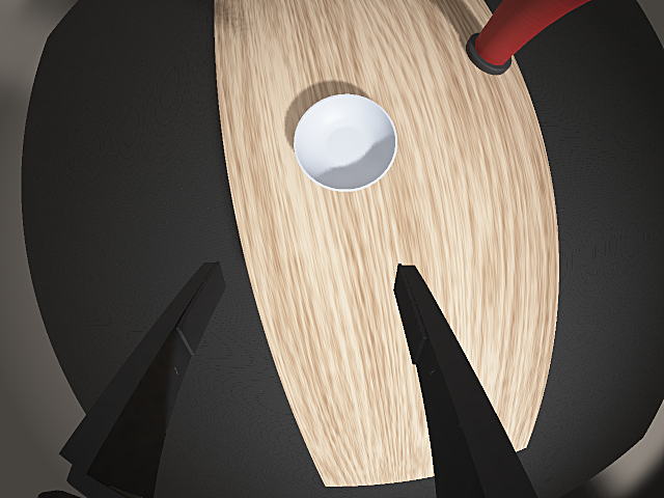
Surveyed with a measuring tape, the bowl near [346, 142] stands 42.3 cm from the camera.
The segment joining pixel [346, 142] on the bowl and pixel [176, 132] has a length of 160.3 cm.
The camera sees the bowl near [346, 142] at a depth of 42.3 cm.
